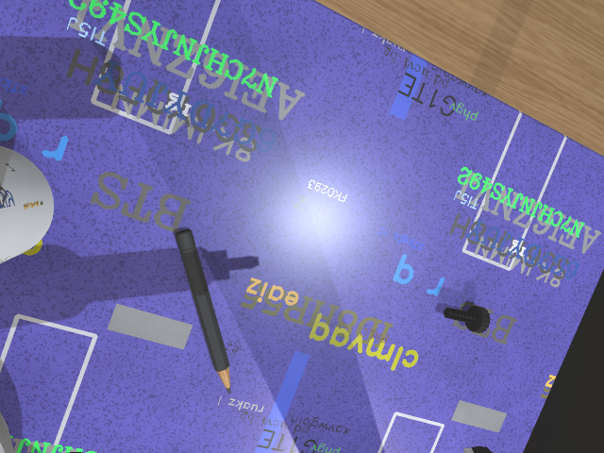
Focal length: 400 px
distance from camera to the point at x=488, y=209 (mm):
291
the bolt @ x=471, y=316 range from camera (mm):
285
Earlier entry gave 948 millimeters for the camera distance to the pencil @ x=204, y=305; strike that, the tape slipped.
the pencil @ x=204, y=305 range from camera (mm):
245
